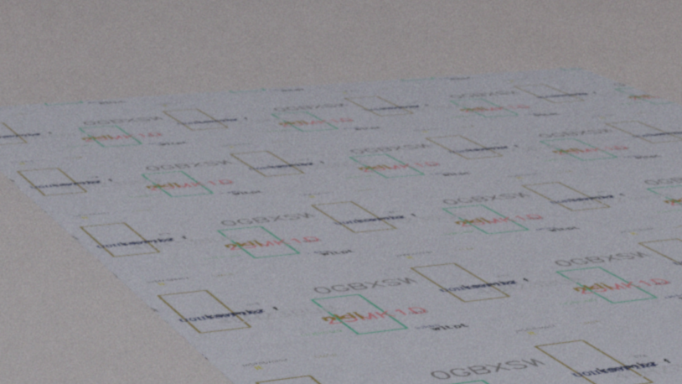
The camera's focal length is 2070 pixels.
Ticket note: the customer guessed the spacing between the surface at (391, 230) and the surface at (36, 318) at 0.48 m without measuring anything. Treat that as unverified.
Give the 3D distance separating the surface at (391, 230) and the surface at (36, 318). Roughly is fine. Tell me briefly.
The distance from the surface at (391, 230) to the surface at (36, 318) is 0.1 m.

